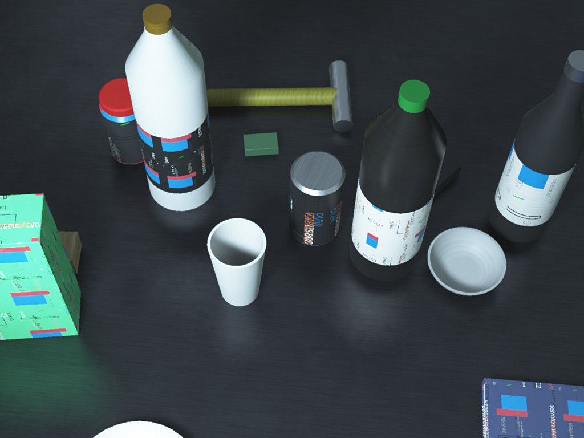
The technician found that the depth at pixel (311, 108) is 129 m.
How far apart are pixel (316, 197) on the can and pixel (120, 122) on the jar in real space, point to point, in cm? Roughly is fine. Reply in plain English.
It's about 28 centimeters.

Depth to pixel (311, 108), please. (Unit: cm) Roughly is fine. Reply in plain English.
129 m can't be right. It looks like about 129 centimeters.

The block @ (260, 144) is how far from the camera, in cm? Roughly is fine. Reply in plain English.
Close to 124 centimeters.

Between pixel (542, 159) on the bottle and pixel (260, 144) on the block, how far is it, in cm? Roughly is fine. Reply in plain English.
approx 39 centimeters

